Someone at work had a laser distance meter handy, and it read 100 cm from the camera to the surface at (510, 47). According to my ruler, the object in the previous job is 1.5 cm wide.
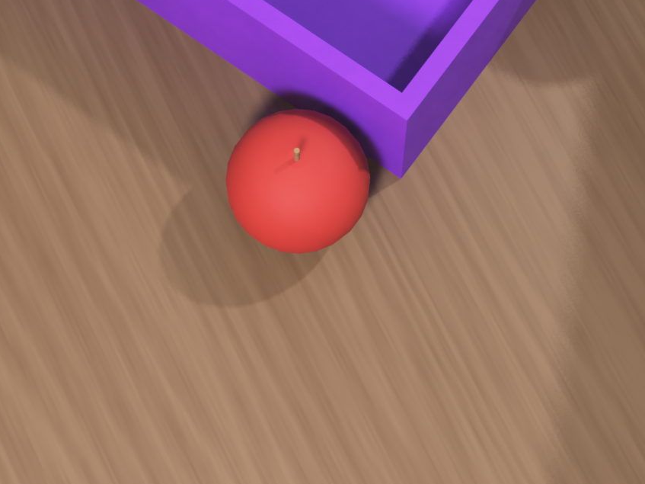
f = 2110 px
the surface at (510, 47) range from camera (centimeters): 100
